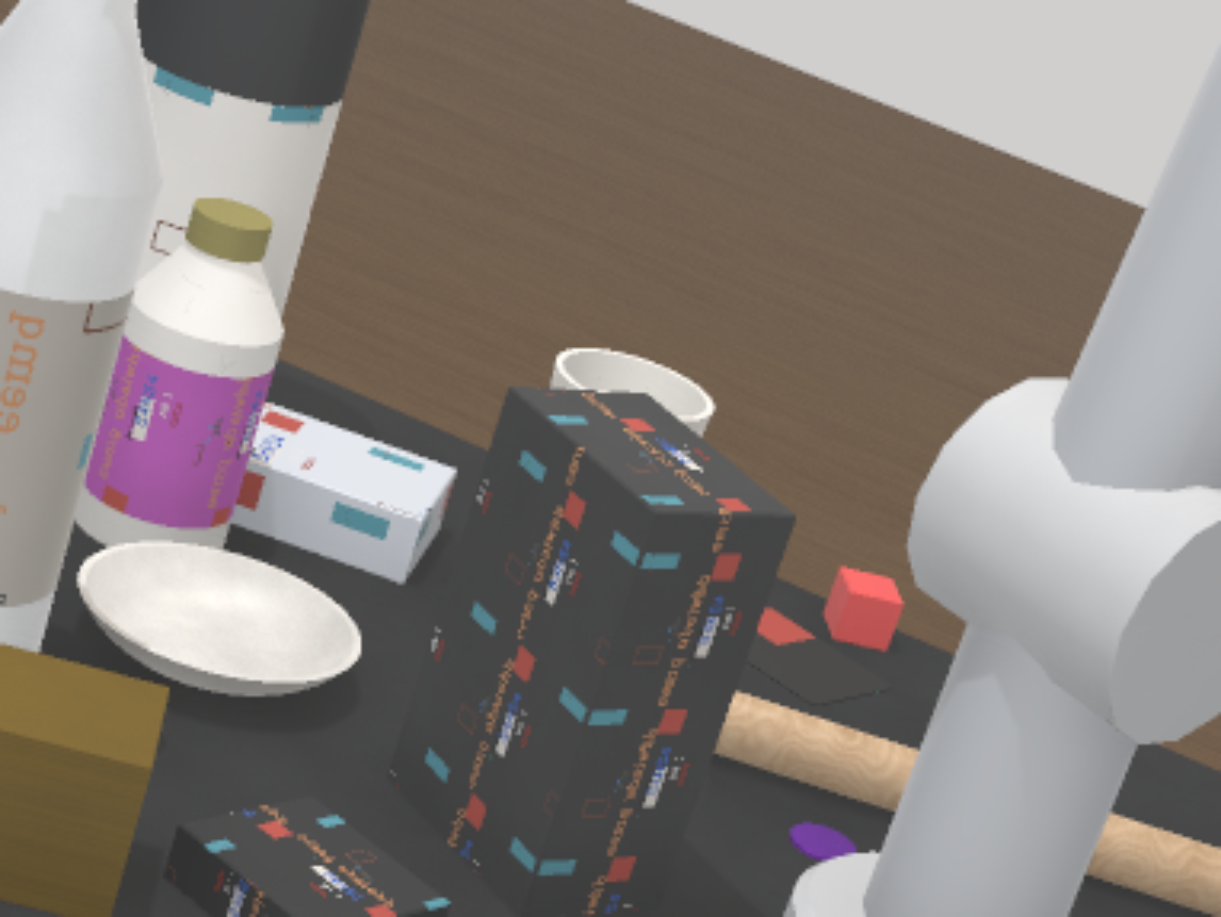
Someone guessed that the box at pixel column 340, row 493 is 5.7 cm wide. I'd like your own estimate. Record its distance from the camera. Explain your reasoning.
Actual span ≈ 7.8 cm
Opposite edges: (250, 463), (437, 529)
Span in the image = sqrt((437 - 250)^2 + (529 - 463)^2) = 198 px
Focal length ≈ 3420 px
Distance = focal length * actual span / span in the image = 3420 * 7.8 / 198 = 134.7 cm
